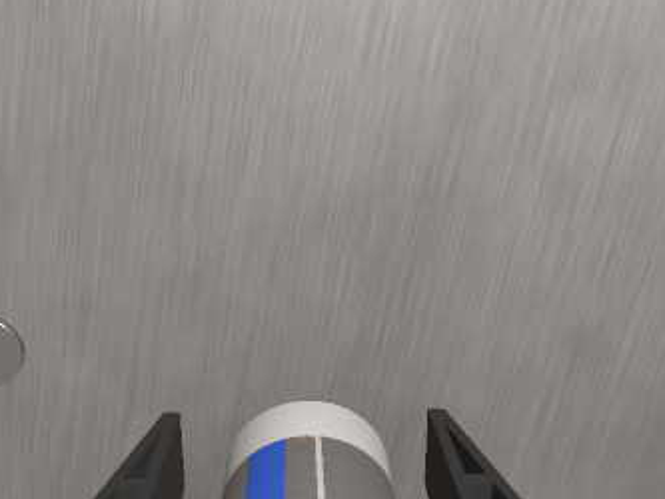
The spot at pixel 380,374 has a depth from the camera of 19.7 cm.
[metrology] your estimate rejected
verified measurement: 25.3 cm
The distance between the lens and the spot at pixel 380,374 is 25.3 cm.
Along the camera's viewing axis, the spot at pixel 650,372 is 25.9 cm out.
